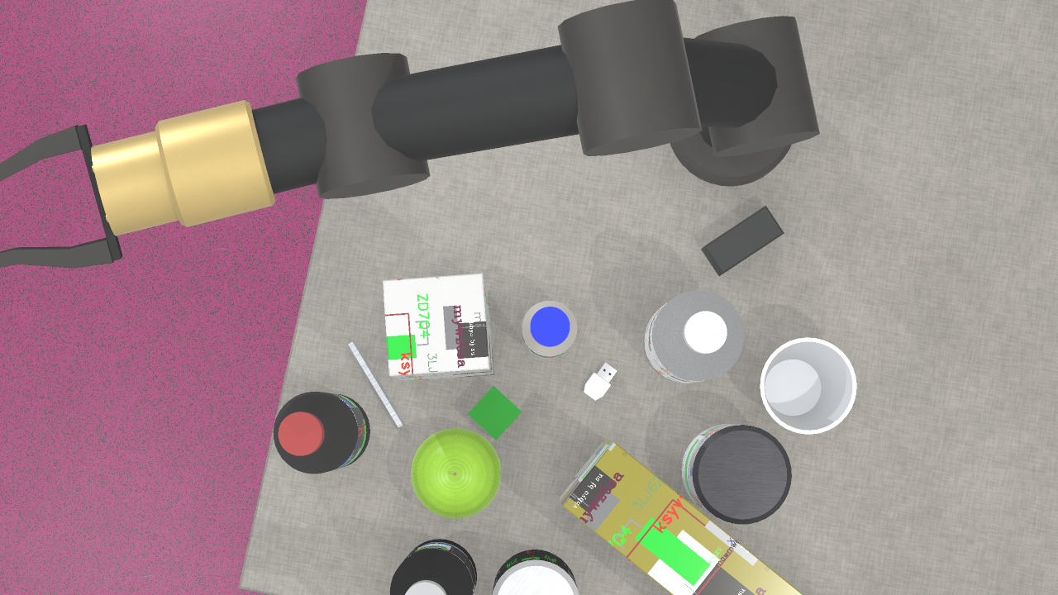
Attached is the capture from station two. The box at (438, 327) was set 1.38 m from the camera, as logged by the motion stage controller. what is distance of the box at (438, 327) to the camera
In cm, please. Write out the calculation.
Distance ≈ 138.0 cm (as stated)
Answer: 138.0 cm
